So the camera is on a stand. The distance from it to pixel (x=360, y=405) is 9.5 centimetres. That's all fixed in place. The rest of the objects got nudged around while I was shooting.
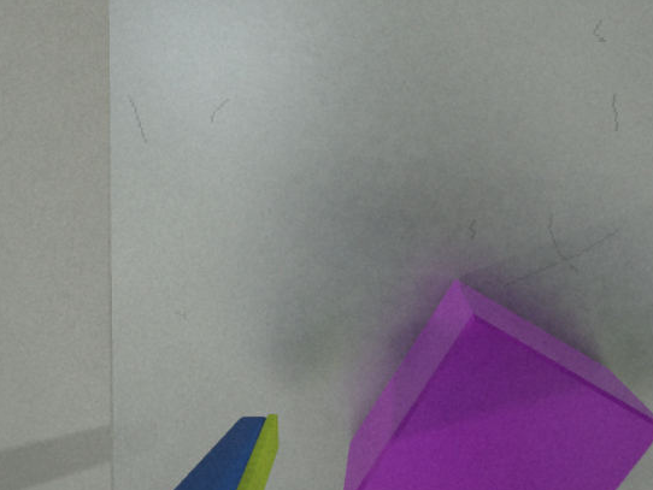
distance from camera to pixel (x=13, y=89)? 9.3 centimetres
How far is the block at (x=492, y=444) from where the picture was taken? 7.2 centimetres
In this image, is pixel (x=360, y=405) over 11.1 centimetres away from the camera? no
